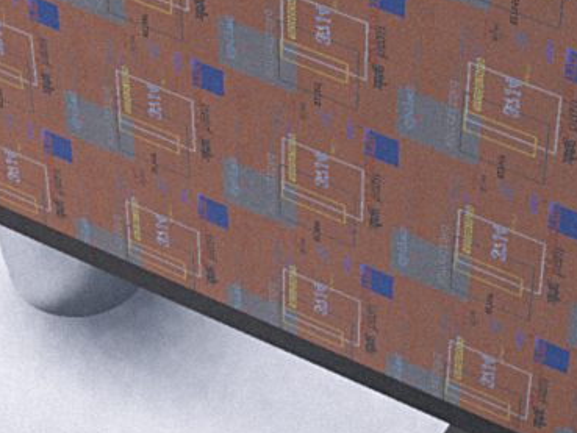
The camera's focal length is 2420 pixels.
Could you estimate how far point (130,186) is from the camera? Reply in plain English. Close to 0.737 metres.
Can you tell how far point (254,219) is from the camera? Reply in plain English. Maybe 0.716 metres.
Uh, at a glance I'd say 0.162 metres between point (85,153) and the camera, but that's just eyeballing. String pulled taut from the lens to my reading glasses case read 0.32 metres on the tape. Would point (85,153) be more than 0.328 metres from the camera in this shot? Yes
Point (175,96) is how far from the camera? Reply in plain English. I'd estimate 0.696 metres.
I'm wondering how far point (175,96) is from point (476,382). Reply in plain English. Roughly 0.122 metres in a straight line.
